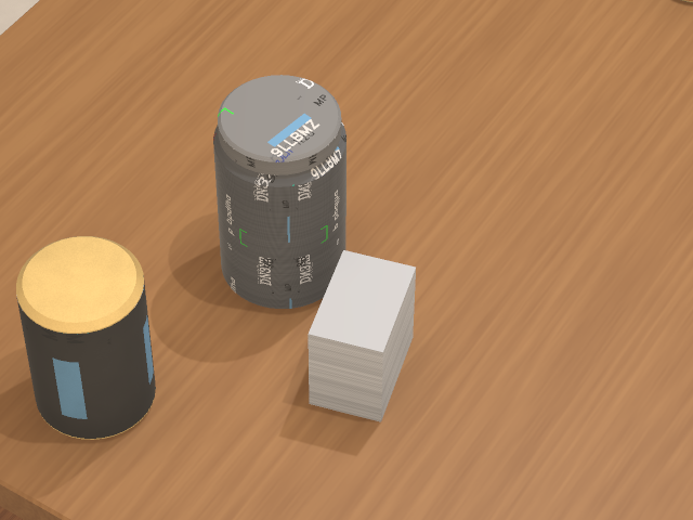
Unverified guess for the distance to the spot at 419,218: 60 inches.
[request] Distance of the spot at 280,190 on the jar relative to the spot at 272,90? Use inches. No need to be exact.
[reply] 3 inches
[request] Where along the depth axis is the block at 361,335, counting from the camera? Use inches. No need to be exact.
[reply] 47 inches
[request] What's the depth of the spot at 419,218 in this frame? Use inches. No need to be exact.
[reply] 53 inches
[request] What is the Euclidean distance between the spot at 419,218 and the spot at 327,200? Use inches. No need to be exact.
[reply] 5 inches
